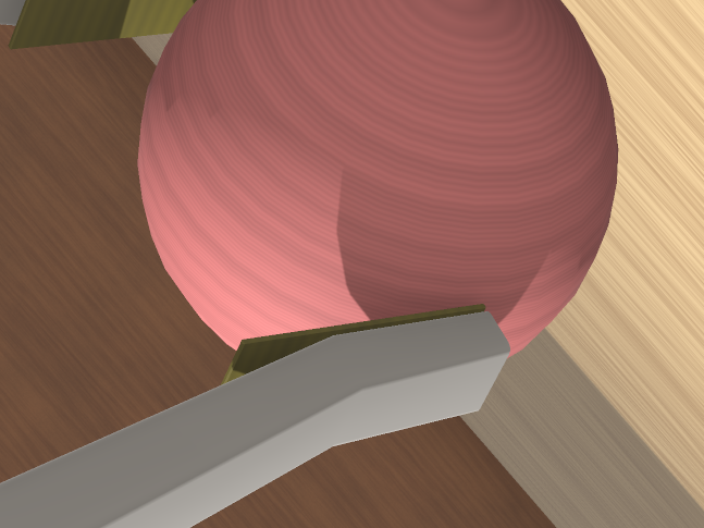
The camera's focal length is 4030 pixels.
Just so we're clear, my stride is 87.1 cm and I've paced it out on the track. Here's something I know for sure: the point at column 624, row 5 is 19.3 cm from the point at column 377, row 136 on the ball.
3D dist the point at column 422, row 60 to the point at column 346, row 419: 6.5 cm
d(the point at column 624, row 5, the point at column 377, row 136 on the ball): 19.3 cm
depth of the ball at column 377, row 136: 70.4 cm
